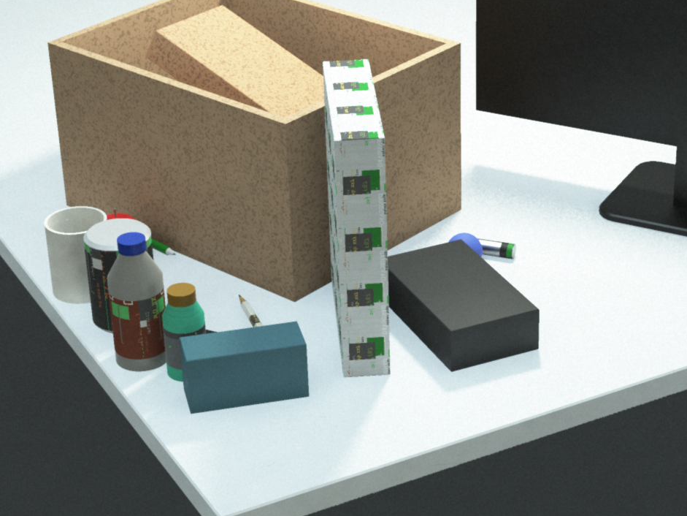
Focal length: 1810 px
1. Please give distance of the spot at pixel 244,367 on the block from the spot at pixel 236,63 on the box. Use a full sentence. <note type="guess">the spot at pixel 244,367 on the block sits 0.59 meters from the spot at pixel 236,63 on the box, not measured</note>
Measured in 3D, the distance from the spot at pixel 244,367 on the block to the spot at pixel 236,63 on the box is 0.46 meters.
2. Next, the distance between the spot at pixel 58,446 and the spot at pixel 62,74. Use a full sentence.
Between the spot at pixel 58,446 and the spot at pixel 62,74, the distance is 1 meter.
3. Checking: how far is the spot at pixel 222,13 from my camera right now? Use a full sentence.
The depth of the spot at pixel 222,13 is 2.23 meters.
